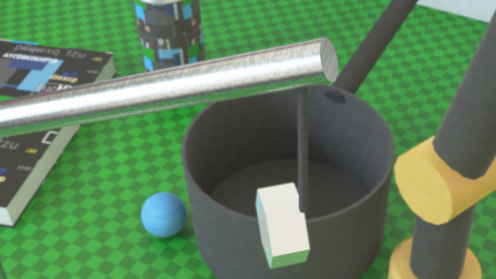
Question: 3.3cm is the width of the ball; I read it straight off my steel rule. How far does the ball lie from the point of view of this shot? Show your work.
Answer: Physical span = 3.3 cm (as stated)
Opposite edges: (143, 224), (183, 204)
Span in the image = √((183 − 143)² + (224 − 204)²) = 45 px
Focal length ≈ 750 px
Distance = focal length × physical span / span in the image = 750 × 3.3 / 45 = 55.0 cm
